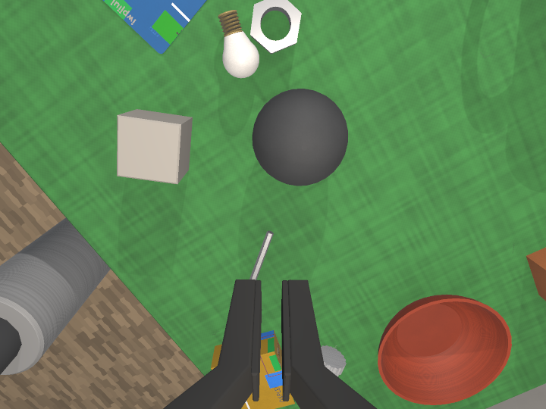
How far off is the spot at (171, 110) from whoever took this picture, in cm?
28.3

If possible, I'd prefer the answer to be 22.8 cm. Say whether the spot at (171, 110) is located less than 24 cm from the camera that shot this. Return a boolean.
False

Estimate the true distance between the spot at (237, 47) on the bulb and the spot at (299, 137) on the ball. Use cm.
7.8

